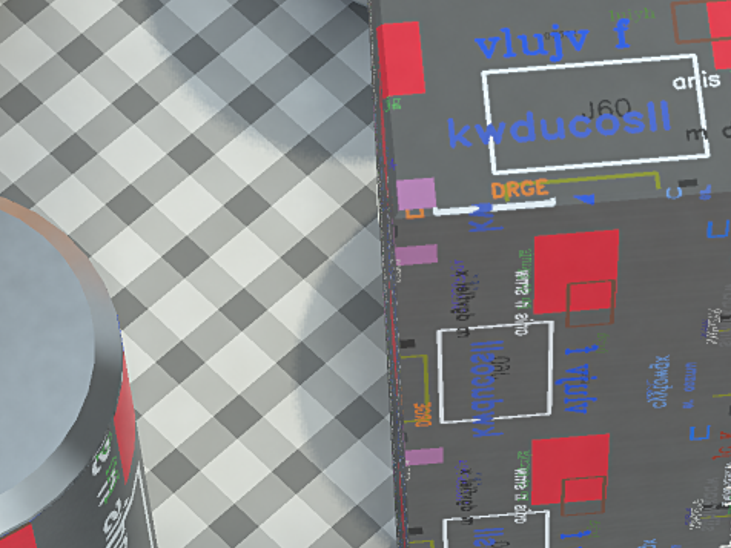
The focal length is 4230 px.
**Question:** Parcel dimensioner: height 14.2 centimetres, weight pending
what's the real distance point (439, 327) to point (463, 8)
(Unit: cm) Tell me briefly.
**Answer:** About 4.5 centimetres.

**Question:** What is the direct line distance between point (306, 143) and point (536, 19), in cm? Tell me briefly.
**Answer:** Straight line: 25.7 centimetres.

